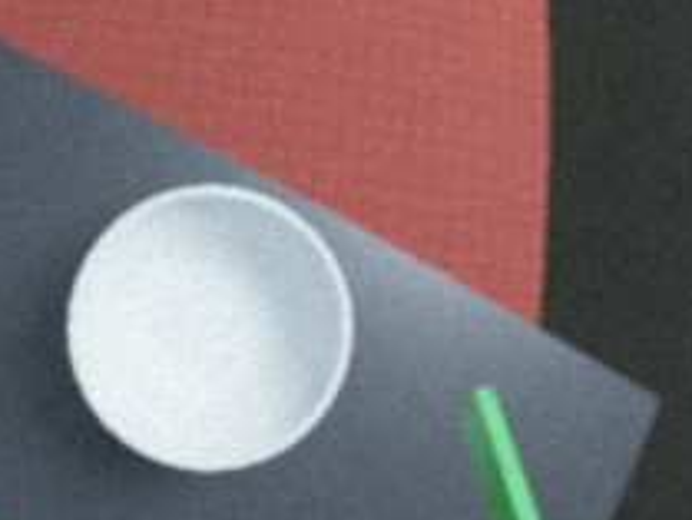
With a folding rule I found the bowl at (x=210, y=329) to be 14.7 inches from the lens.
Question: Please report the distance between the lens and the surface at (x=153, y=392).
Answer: 14.1 inches

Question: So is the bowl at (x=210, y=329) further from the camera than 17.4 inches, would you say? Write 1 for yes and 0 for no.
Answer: 0

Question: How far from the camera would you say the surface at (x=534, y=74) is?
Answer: 17.6 inches

